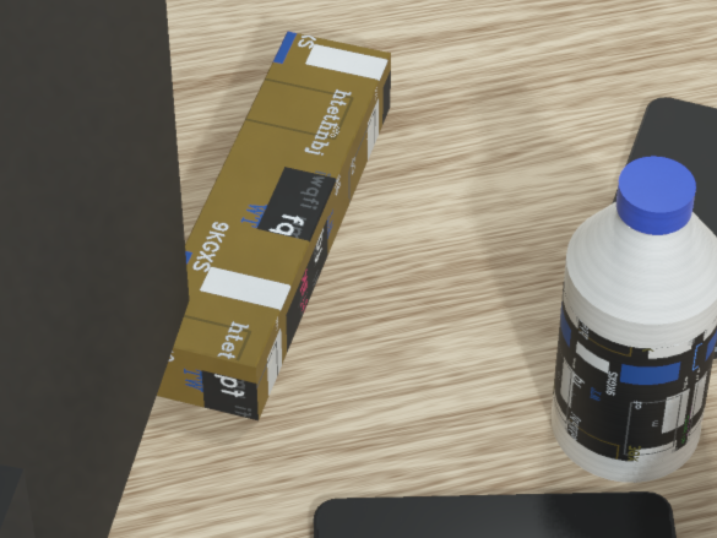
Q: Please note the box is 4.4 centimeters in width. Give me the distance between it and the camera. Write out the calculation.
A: Real span = 4.4 cm, as given
Edges: (208, 197), (329, 248)
Span in the image = sqrt((329 - 208)^2 + (248 - 197)^2) = 131 px
Focal length: about 2330 px
Depth = focal length * real span / span in the image = 2330 * 4.4 / 131 = 78.3 cm
